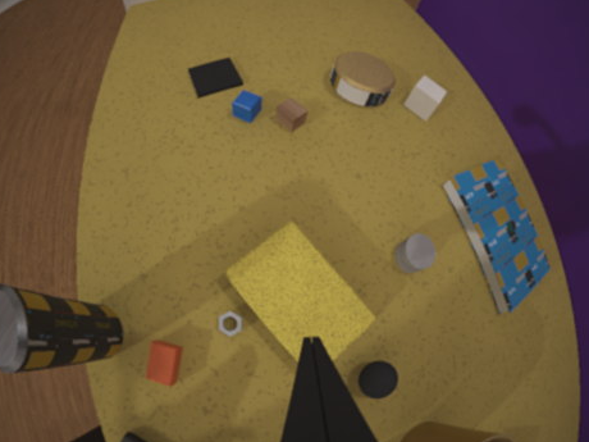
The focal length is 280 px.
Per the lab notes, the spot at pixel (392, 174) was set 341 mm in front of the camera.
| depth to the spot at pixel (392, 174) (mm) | 341 |
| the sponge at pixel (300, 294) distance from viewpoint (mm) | 241 |
